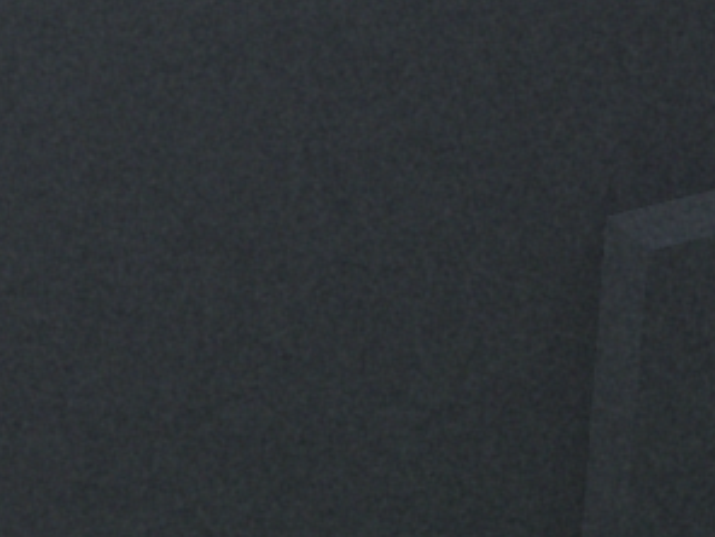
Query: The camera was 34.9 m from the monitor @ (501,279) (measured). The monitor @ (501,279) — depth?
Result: 34.9 m can't be right. It looks like about 34.9 inches.
